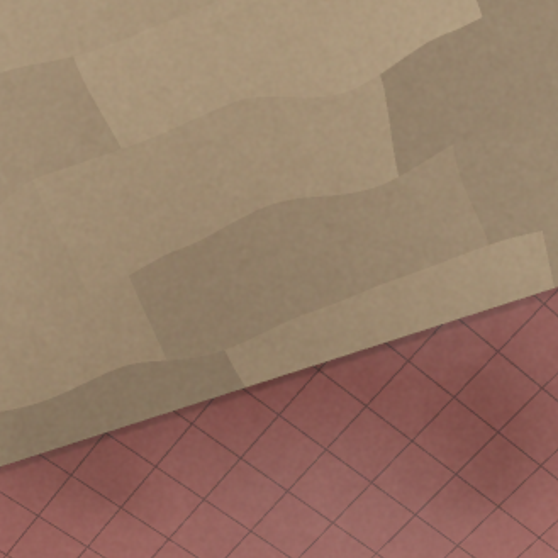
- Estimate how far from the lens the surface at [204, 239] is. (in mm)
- roughly 124mm
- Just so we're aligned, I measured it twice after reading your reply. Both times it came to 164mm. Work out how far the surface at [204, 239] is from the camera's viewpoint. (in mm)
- 164mm
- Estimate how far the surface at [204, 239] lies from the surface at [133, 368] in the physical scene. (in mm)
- roughly 37mm
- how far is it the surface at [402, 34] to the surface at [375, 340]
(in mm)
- roughly 69mm
